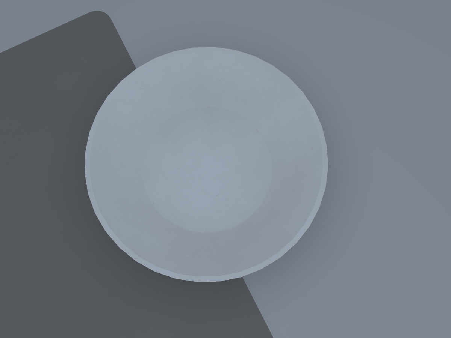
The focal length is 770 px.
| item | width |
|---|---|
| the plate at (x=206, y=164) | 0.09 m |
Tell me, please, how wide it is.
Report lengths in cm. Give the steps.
Actual span = 9.0 cm (given)
No estimate is needed, so the answer is 9.0 cm.
